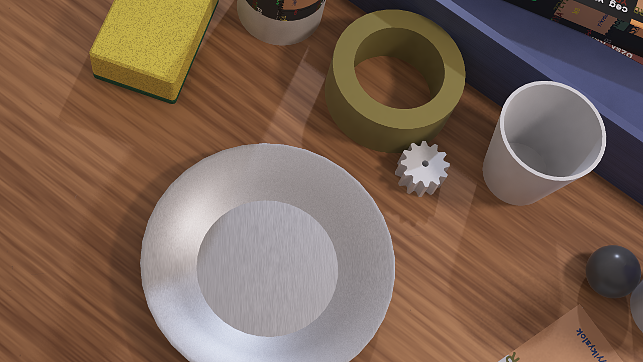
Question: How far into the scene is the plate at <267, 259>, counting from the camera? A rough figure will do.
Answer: Roughly 29 inches

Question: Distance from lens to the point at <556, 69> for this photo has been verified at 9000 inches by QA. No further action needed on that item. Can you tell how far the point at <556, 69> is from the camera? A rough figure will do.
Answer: Roughly 33 inches. The 9000 inches figure must have the wrong number or unit.

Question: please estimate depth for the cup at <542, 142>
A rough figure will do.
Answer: Roughly 31 inches

